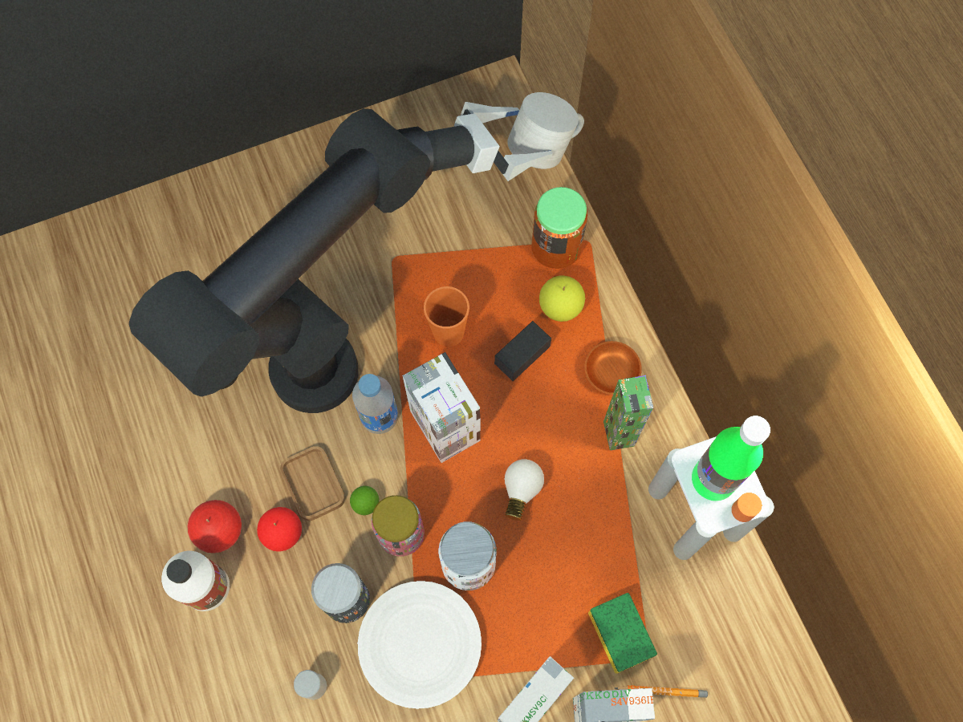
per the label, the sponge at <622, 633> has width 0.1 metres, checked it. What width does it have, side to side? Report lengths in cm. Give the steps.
Real size = 10.0 cm, as given
So the width is 10.0 cm.
